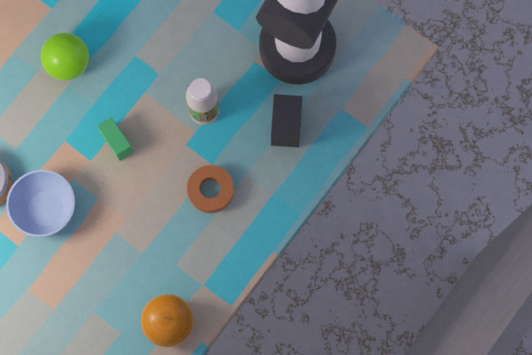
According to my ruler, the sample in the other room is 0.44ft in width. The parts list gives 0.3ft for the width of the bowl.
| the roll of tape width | 0.2ft |
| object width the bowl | 0.3ft |
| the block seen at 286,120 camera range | 4.9ft |
